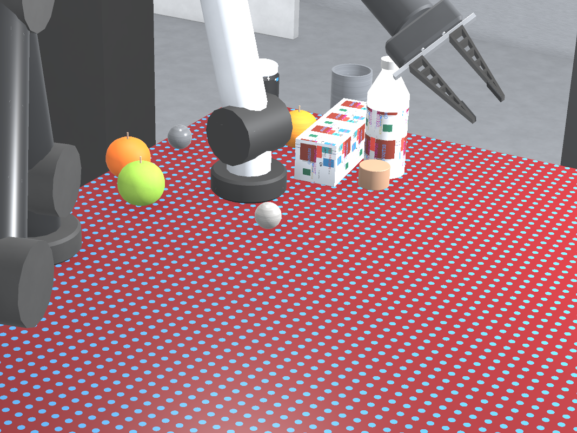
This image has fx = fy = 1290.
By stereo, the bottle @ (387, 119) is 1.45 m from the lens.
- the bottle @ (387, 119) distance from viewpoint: 1.45 m.
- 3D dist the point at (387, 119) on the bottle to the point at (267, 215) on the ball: 0.21 m.
